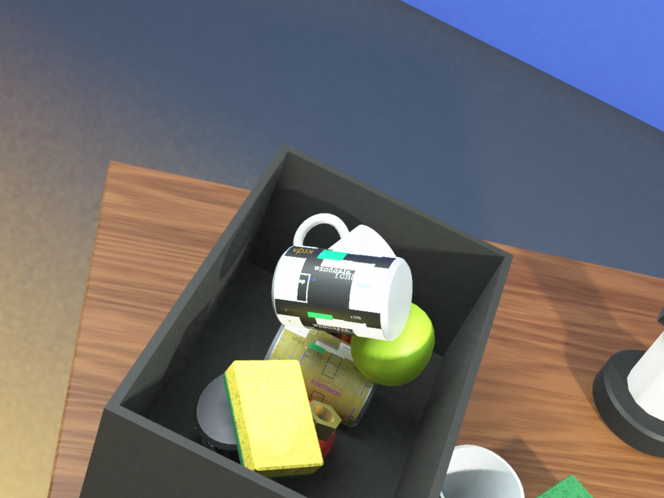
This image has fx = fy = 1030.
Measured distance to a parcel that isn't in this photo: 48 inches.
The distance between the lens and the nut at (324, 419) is 37.2 inches.
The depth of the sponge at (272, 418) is 34.5 inches.
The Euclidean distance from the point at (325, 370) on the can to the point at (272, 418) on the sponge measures 5 inches.
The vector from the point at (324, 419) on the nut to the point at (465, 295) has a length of 9 inches.
